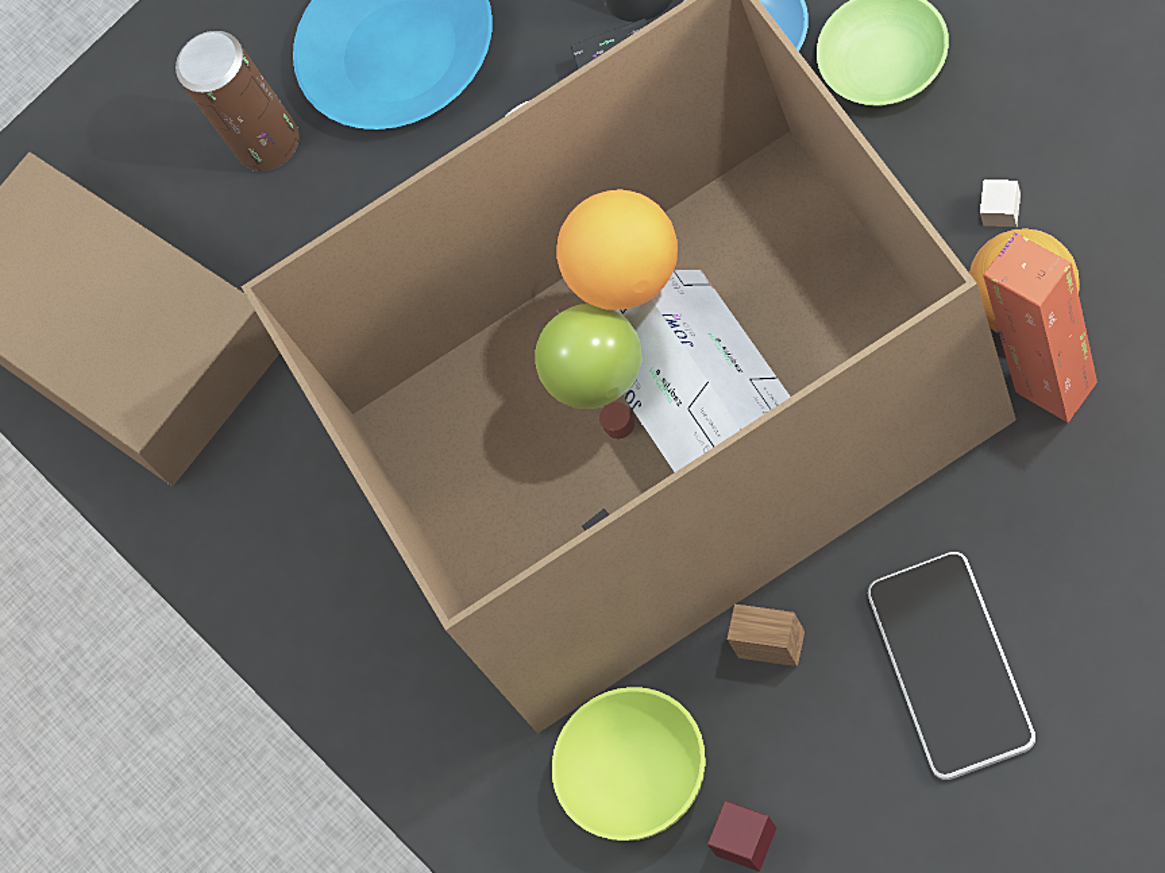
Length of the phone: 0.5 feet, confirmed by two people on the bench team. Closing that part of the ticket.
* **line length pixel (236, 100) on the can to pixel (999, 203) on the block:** 1.9 feet
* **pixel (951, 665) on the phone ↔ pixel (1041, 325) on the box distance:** 0.8 feet
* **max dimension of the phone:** 0.5 feet
